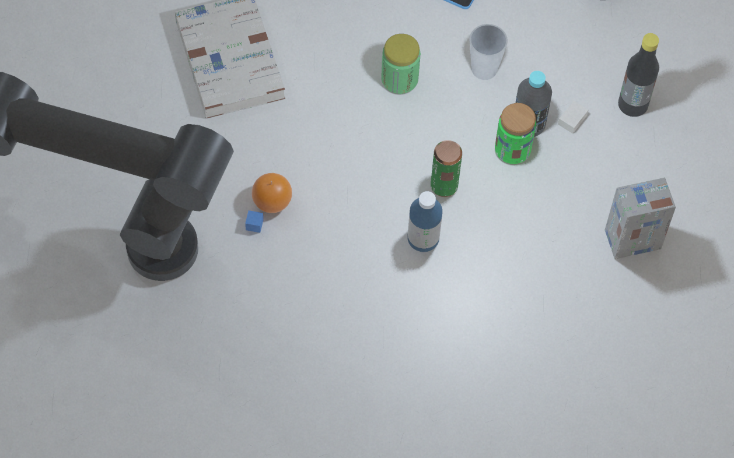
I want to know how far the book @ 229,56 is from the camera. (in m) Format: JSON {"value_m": 3.79}
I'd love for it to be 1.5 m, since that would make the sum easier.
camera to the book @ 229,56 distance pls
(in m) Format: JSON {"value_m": 3.79}
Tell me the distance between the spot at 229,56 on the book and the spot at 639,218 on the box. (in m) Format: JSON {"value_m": 0.87}
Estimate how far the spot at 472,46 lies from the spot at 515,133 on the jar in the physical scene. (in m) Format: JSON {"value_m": 0.21}
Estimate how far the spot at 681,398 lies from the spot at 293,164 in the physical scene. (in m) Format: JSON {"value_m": 0.86}
